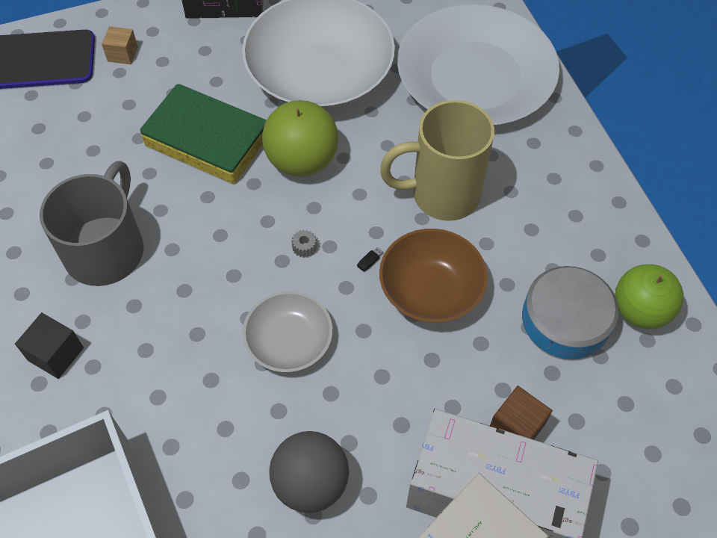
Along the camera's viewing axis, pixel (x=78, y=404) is 80.9cm out.
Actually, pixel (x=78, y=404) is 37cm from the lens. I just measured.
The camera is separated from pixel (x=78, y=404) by 37cm.
